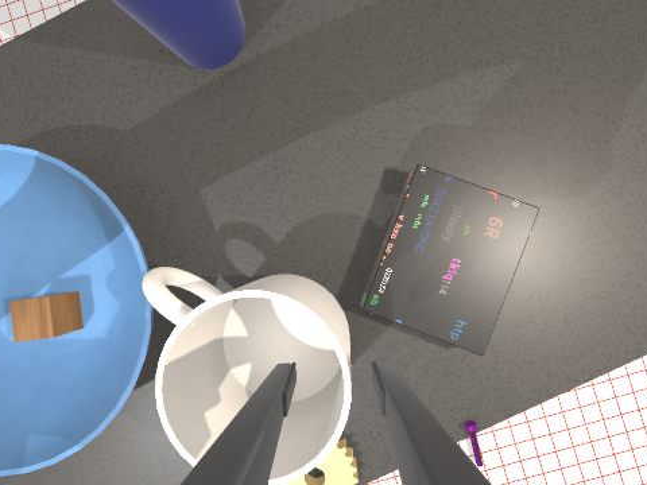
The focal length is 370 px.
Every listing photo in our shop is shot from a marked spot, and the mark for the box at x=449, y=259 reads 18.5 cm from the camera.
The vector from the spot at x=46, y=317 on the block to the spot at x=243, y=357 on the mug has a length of 10.5 cm.
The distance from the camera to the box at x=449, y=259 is 18.5 cm.
